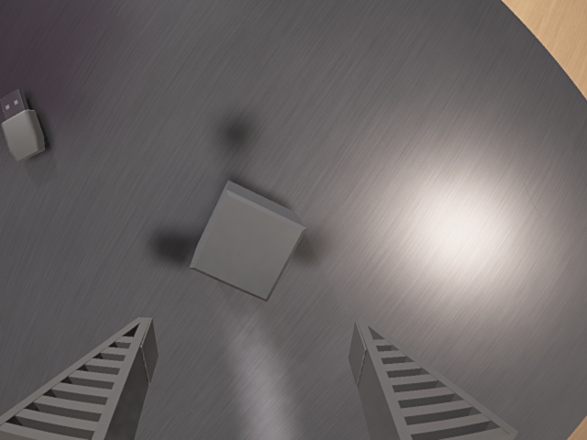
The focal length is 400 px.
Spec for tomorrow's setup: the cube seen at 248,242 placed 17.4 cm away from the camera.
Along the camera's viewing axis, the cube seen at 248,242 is 14.7 cm out.
